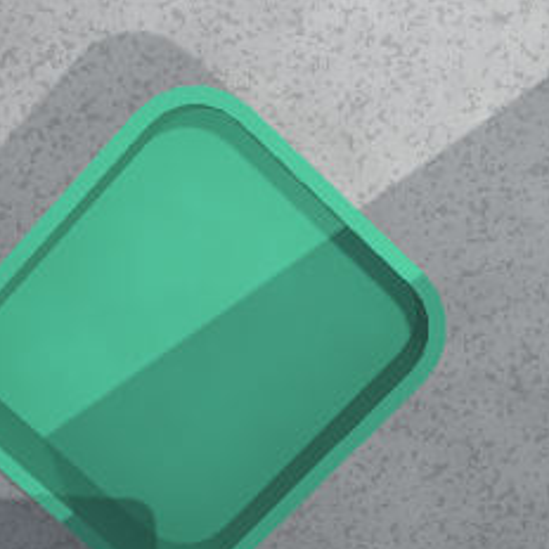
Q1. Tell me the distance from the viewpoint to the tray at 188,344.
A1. Roughly 43 cm.

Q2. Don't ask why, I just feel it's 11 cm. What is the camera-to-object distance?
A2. 43 cm or so.

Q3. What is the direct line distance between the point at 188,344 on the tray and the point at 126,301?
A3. They're about 3.6 cm apart.

